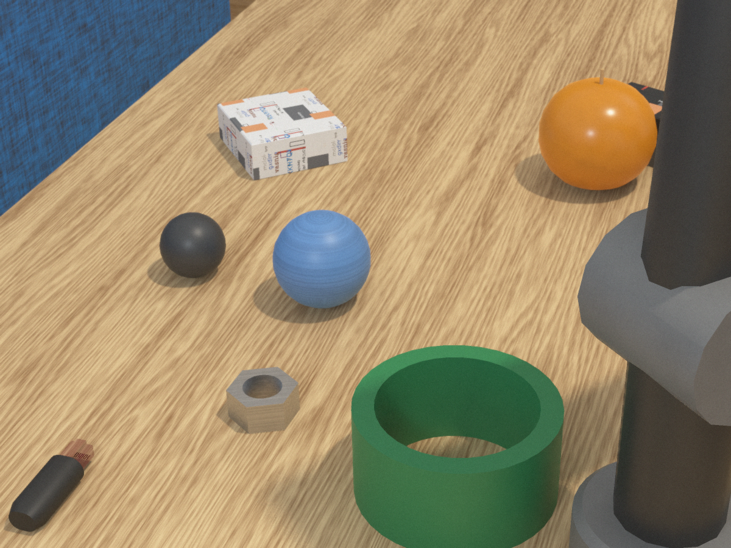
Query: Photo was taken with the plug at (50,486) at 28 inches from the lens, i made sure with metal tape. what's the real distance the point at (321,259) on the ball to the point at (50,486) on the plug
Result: I get 9.4 inches.
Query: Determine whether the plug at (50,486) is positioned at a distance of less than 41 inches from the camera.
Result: Yes.
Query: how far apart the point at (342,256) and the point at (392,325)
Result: It comes to 2.4 inches.
